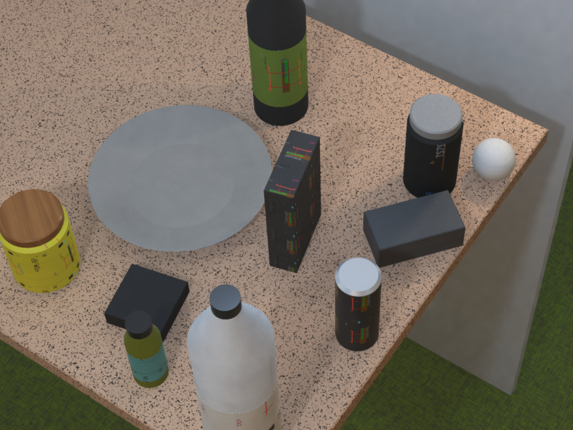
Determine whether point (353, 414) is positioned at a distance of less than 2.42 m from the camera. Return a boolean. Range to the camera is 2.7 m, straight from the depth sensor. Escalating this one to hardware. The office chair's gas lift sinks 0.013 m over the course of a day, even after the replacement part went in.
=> False
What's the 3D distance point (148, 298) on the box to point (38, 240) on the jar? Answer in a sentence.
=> In the real scene, point (148, 298) on the box and point (38, 240) on the jar are separated by 0.17 m, point to point.
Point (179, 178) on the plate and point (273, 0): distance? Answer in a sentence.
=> Taking depth into account, point (179, 178) on the plate and point (273, 0) are 0.3 m apart.
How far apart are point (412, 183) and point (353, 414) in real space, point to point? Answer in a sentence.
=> The segment joining point (412, 183) and point (353, 414) has a length of 1.04 m.
